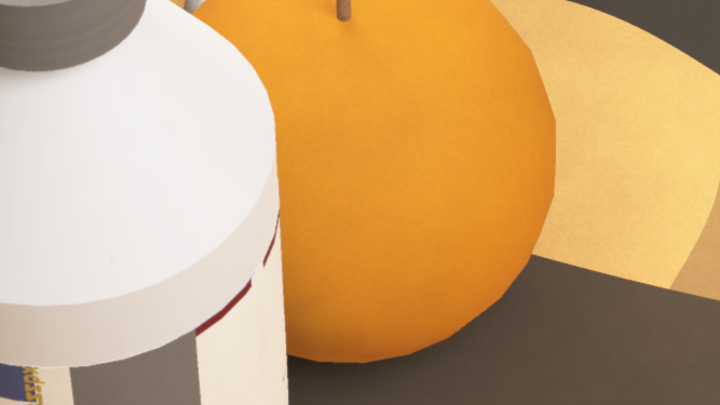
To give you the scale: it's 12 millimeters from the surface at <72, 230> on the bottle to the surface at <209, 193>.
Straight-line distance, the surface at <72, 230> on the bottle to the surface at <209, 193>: 12 millimeters.
